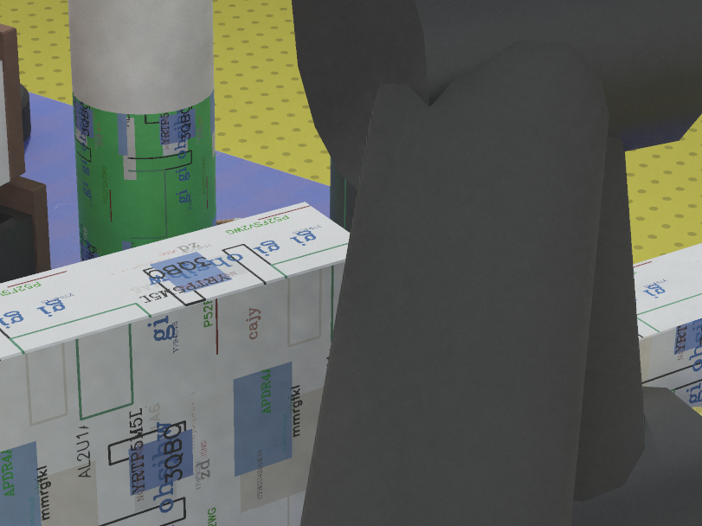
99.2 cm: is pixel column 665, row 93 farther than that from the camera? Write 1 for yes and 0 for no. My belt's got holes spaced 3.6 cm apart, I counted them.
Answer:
0
